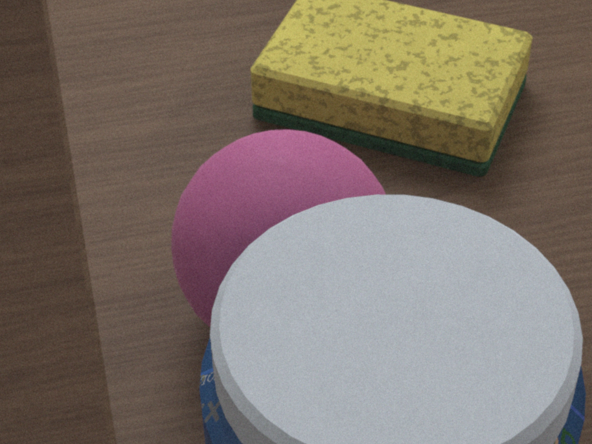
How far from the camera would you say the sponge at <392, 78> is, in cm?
Approx. 44.6 centimeters.
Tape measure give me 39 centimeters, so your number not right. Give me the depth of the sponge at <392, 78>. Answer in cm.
39 centimeters.
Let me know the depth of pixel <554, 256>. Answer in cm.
Approx. 36.6 centimeters.
